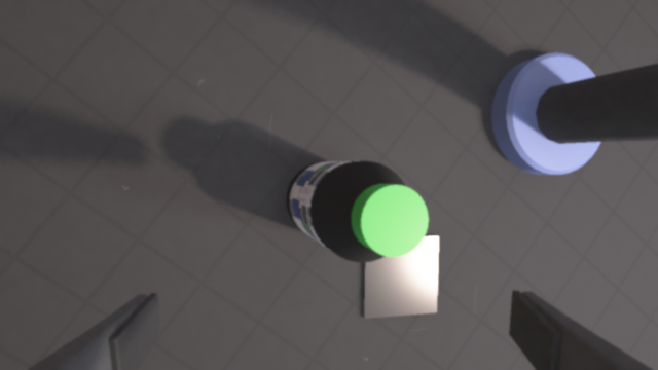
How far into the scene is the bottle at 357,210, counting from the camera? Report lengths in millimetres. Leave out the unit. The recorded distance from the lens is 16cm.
160
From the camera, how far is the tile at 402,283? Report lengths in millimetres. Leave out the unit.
272
